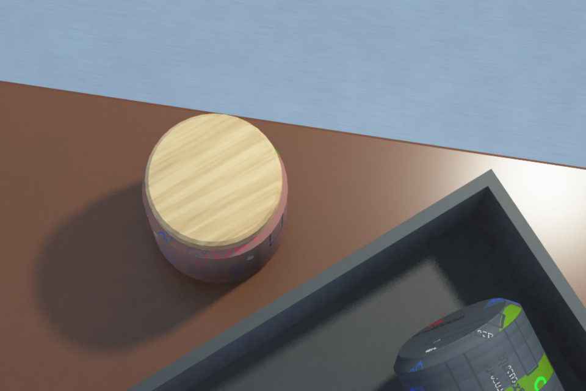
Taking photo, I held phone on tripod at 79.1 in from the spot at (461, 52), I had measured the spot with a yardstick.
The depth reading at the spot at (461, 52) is 79.1 in.
